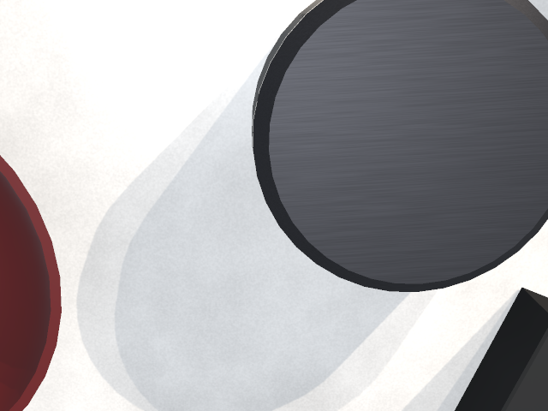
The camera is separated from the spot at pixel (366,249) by 7.1 inches.
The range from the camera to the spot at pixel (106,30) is 7.8 inches.
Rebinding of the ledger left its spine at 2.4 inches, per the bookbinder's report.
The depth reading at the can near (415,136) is 6.8 inches.
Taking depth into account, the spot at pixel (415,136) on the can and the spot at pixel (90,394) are 5.4 inches apart.
